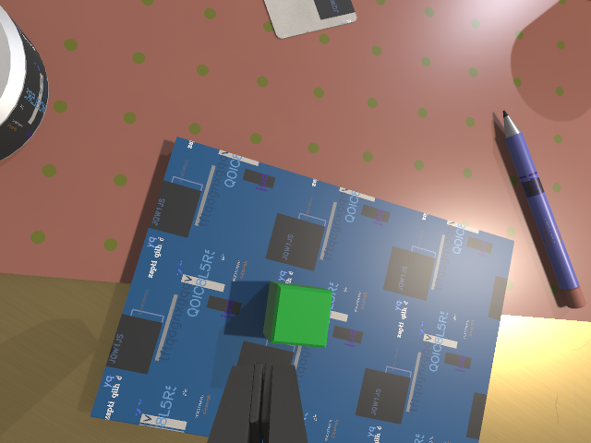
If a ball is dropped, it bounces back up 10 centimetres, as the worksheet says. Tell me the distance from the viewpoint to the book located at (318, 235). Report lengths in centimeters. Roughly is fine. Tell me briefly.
I'd estimate 22 centimetres.
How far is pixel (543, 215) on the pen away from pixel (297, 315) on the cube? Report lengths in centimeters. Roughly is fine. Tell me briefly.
Straight line: 18 centimetres.
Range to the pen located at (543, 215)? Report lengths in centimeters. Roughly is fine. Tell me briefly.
It's about 26 centimetres away.
